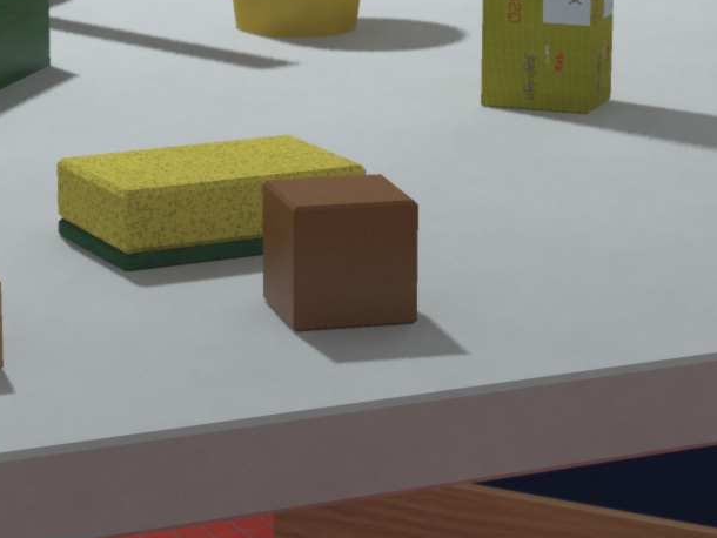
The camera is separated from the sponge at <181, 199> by 98.4 centimetres.
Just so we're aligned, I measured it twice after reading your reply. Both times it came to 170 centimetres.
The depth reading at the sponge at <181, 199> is 170 centimetres.
